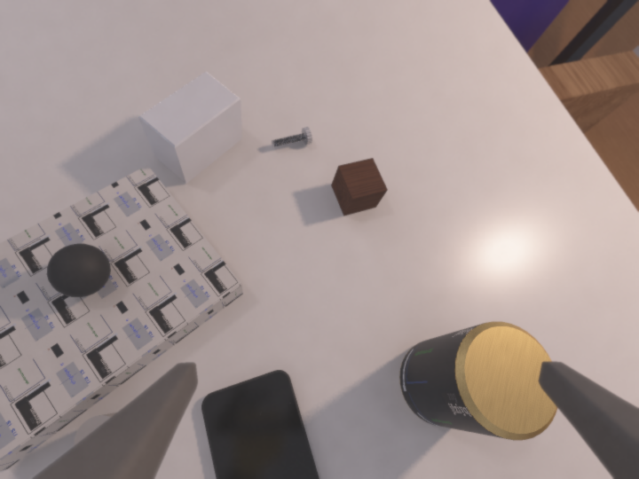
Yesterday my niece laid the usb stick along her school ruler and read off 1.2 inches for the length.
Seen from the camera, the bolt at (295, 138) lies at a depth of 15.9 inches.
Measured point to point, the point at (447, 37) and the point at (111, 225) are 19.7 inches apart.
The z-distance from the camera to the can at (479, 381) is 9.4 inches.
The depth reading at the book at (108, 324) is 11.1 inches.
